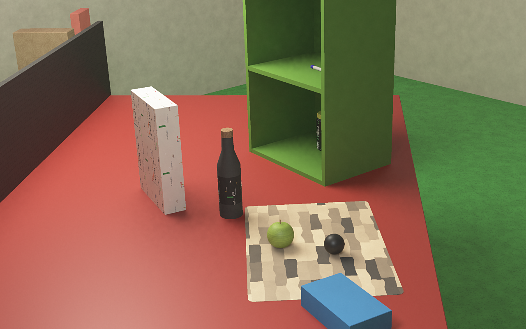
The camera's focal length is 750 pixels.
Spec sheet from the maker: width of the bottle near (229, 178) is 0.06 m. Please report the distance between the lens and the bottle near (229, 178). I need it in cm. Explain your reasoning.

Physical size = 6.0 cm, as given
Endpoints: (217, 174), (240, 172)
Apparent size = √((240 - 217)² + (174 - 172)²) = 23 px
Distance from the camera = focal length · physical size / apparent size = 750 · 6.0 / 23 = 195.7 cm
